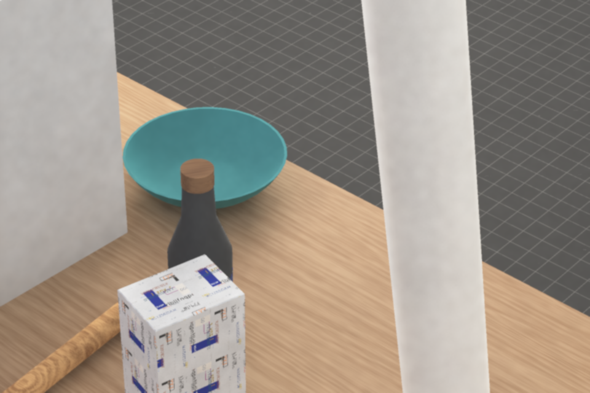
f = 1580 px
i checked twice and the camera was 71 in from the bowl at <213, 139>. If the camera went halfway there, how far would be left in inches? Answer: 35.5
